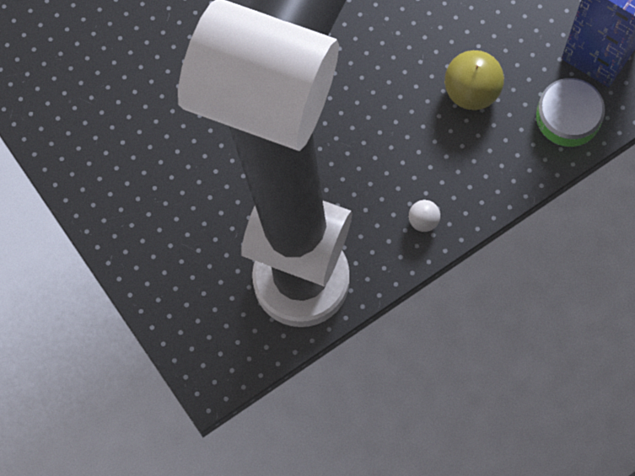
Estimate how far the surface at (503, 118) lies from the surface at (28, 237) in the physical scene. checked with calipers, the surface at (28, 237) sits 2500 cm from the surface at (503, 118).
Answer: I think there's been a mix-up: it looks like 125.3 cm, not 2500 cm.
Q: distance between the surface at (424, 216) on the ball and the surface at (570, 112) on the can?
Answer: About 23.7 cm, straight-line.
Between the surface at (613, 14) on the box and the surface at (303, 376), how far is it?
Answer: My estimate is 119.9 cm.
